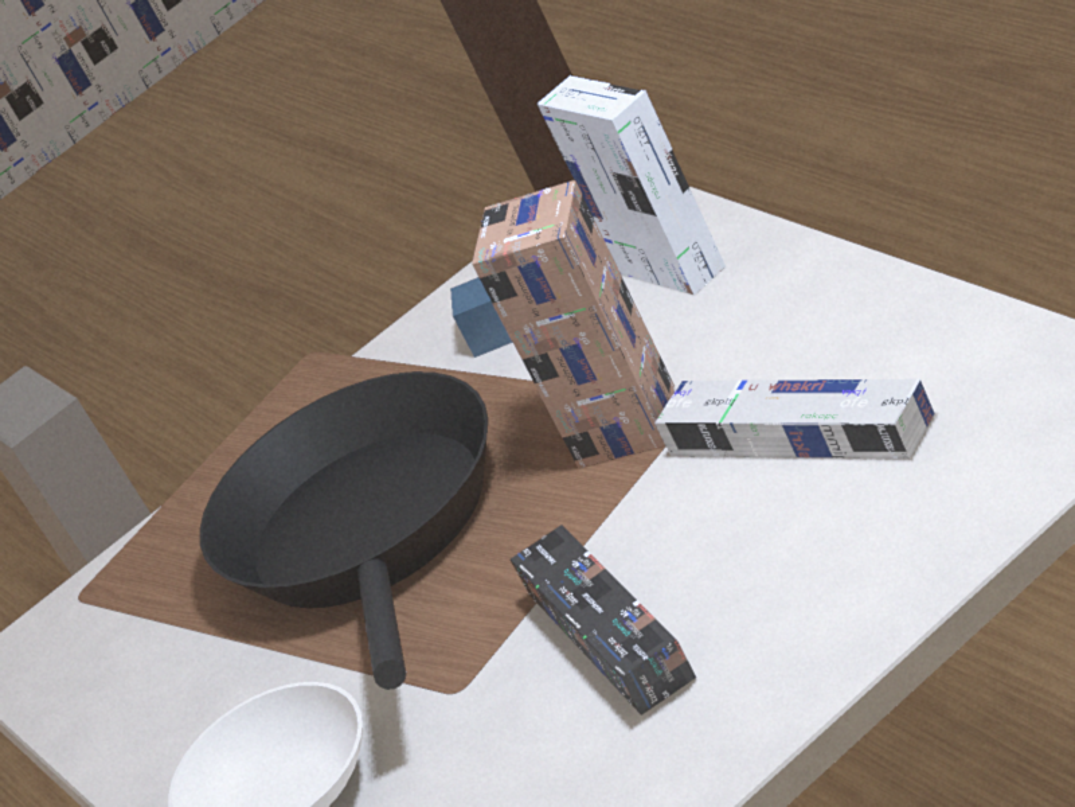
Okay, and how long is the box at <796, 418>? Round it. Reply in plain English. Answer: I make the box at <796, 418> about 20 centimeters.
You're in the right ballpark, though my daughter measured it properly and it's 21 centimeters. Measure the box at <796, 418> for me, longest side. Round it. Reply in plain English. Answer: 21 centimeters.
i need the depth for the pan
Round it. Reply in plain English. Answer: The camera is 217 centimeters from the pan.
